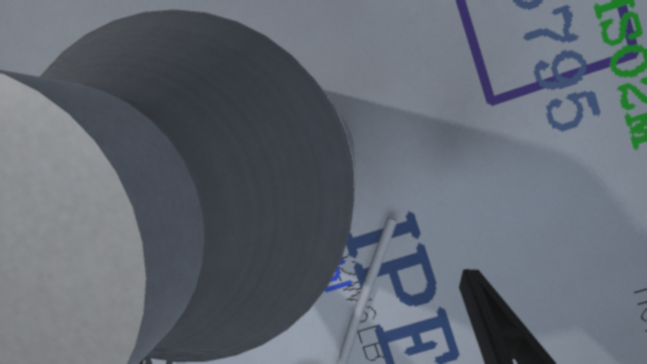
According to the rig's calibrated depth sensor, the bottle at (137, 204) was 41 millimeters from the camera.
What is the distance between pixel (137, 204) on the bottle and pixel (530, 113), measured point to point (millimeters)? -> Straight line: 201 millimeters.
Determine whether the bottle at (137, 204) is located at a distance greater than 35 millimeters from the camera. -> Yep.
